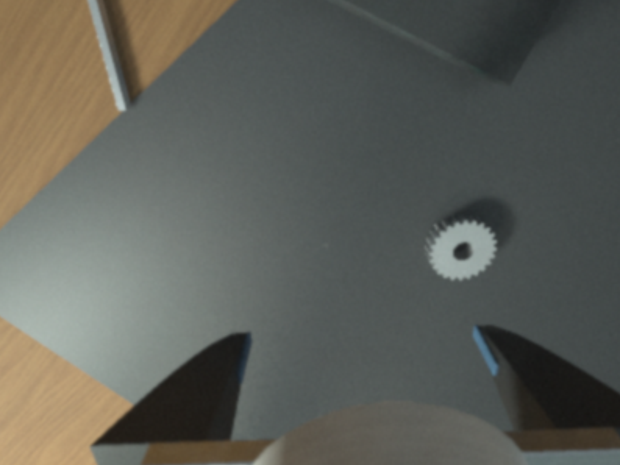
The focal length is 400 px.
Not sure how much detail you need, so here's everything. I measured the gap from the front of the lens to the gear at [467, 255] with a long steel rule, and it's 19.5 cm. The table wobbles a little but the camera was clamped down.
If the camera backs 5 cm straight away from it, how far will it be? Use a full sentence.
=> That would be 24.5 cm.
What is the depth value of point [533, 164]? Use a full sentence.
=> The range from the camera to point [533, 164] is 18.1 cm.
